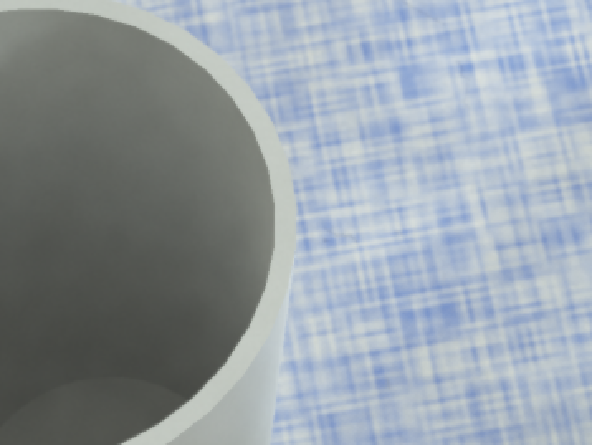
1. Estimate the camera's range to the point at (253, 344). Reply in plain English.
Somewhere near 35.8 centimetres.
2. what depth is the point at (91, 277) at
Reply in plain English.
Estimated at 44.6 centimetres.
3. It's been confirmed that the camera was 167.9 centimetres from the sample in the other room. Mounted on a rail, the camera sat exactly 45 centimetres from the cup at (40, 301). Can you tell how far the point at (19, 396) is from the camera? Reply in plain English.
The camera is 46.9 centimetres from the point at (19, 396).
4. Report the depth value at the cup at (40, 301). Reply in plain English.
45 centimetres, going by the figure you gave.
